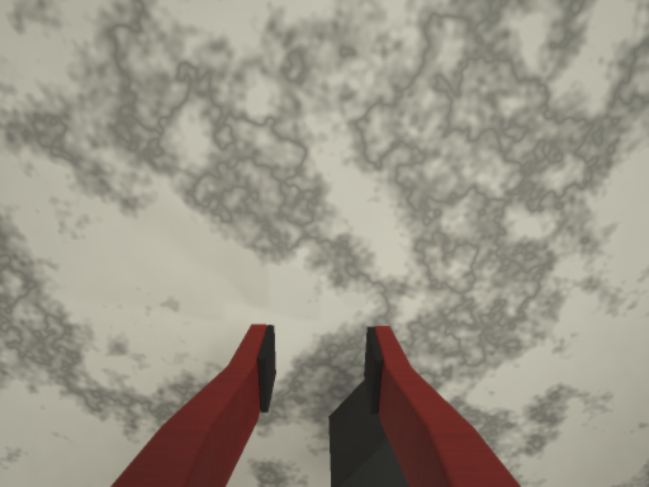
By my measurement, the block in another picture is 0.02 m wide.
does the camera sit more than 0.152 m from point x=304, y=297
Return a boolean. False
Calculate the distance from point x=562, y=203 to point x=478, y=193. About 0.033 m, straight-line.
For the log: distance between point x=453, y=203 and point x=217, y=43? ~0.098 m
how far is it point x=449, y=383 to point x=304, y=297 Around 0.078 m, point to point.
